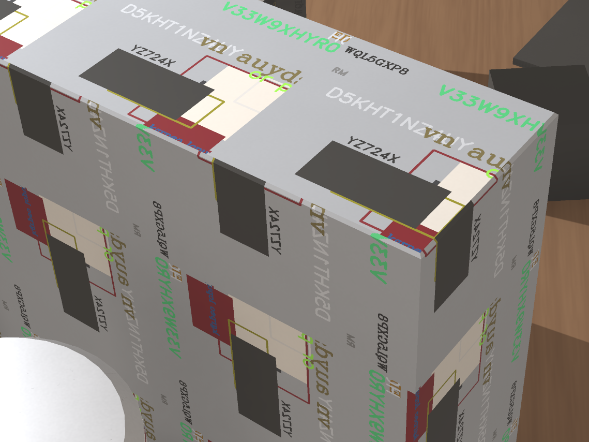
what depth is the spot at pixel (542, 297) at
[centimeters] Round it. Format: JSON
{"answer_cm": 48}
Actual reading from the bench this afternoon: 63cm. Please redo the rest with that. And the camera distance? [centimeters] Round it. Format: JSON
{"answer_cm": 63}
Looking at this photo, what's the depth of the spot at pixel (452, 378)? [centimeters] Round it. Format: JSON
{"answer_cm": 42}
